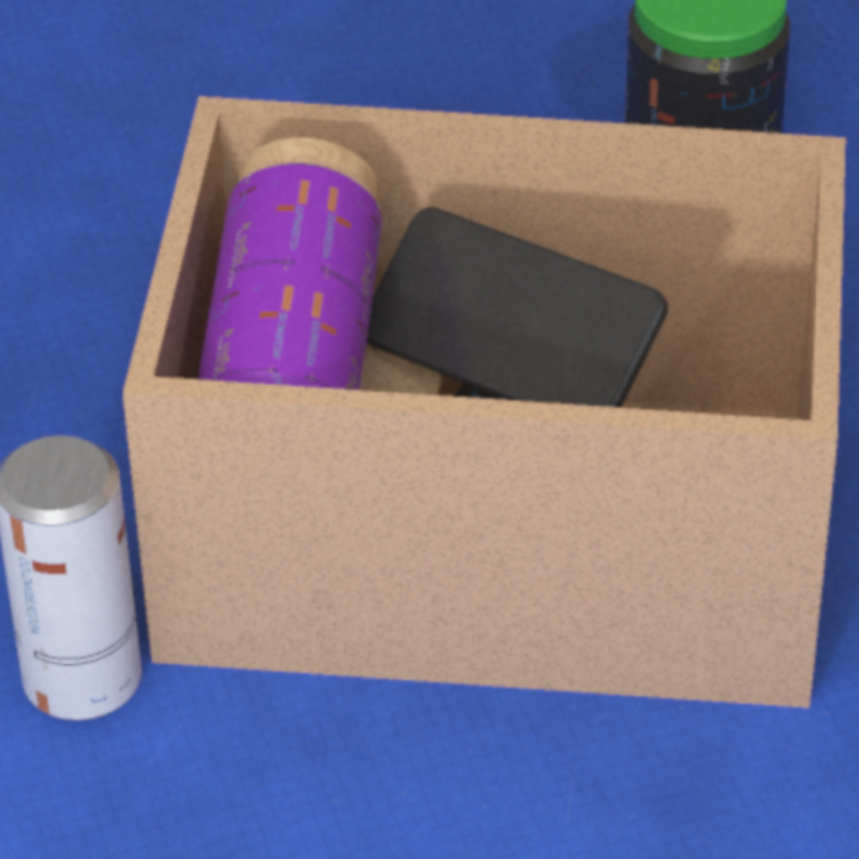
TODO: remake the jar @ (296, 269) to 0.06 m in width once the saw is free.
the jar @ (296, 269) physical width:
0.07 m
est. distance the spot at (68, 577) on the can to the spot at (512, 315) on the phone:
0.23 m
